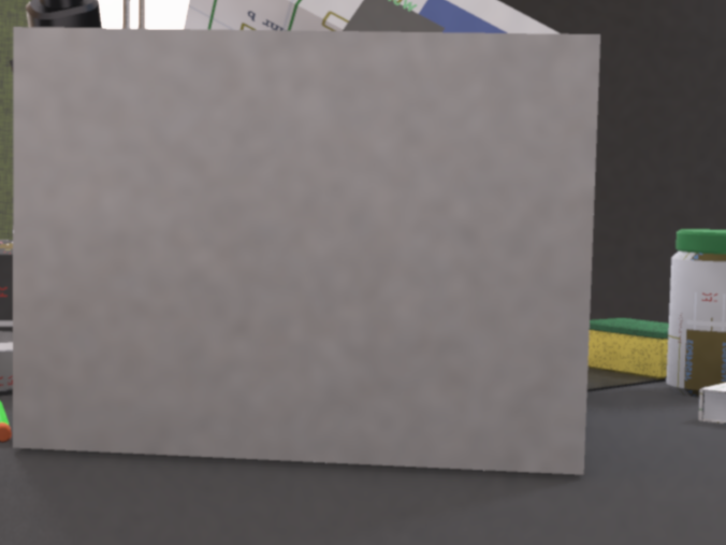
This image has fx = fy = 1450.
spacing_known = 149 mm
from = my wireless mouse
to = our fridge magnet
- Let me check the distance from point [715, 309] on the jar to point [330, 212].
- A string stretched from point [715, 309] on the jar to point [330, 212] would measure 378 mm.
